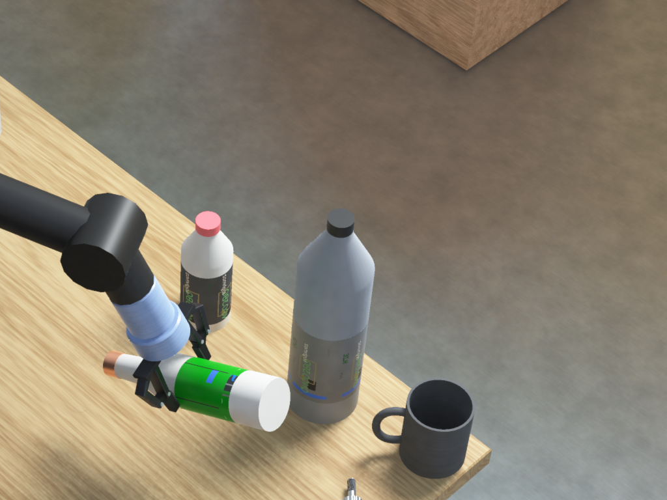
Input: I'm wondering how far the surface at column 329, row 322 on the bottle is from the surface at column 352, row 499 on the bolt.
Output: 0.21 m
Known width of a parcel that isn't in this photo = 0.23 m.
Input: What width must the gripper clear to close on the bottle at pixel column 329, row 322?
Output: 0.09 m
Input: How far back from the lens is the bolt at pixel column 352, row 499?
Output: 2.15 m
